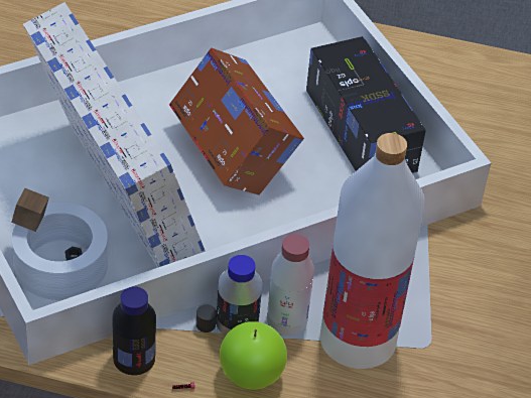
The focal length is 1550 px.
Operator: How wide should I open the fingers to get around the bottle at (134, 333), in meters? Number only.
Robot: 0.05
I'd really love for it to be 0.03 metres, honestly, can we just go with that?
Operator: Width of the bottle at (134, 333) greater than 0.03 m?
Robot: yes
